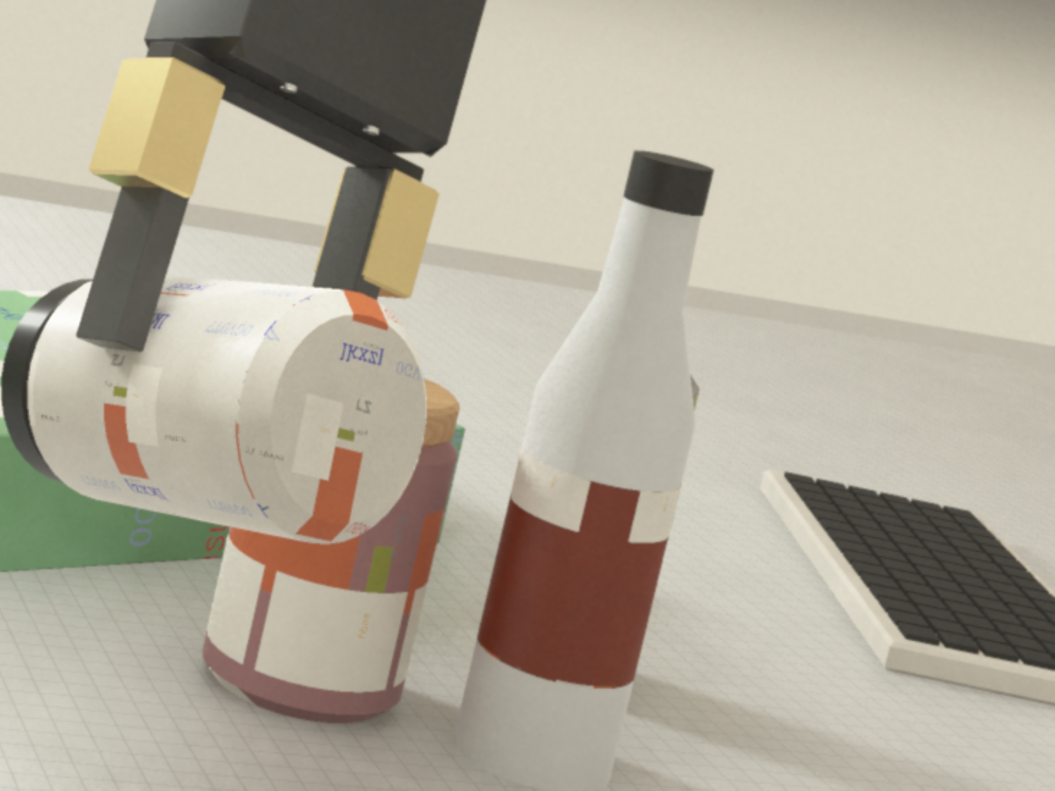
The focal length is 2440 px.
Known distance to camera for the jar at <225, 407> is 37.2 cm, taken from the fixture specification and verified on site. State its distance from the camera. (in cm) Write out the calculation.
Depth ≈ 37.2 cm (as stated)
So the depth is 37.2 cm.
